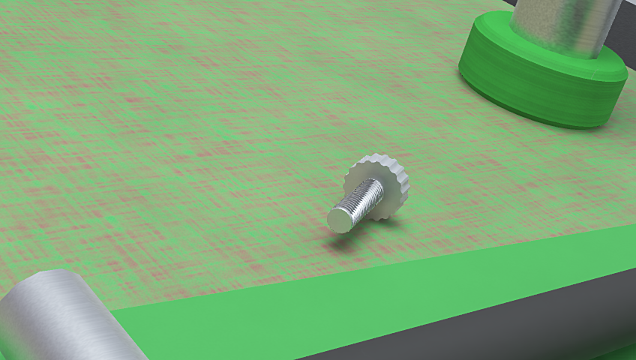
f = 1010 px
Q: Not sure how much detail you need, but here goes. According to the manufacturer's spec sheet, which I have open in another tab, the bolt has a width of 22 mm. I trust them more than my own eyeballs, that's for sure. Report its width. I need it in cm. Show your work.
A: True span = 2.2 cm (as stated)
So the width is 2.2 cm.
